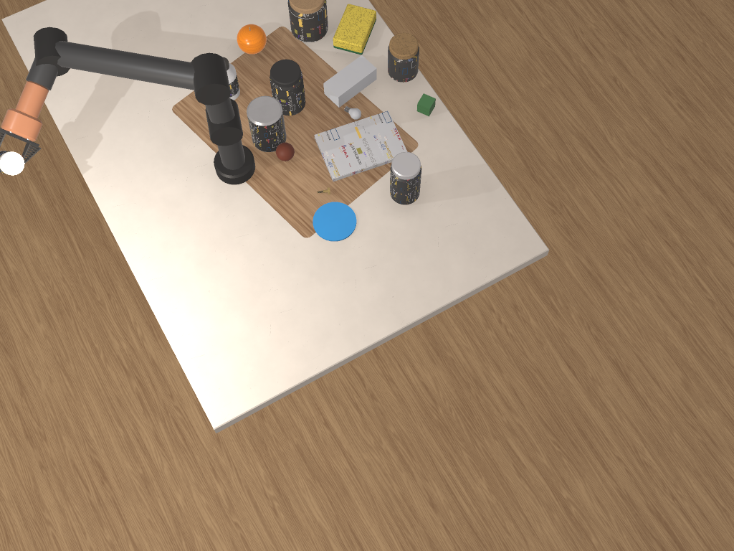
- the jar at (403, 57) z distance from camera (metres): 2.13
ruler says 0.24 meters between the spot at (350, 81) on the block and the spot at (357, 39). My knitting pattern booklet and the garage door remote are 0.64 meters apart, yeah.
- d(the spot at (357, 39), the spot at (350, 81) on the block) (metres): 0.24
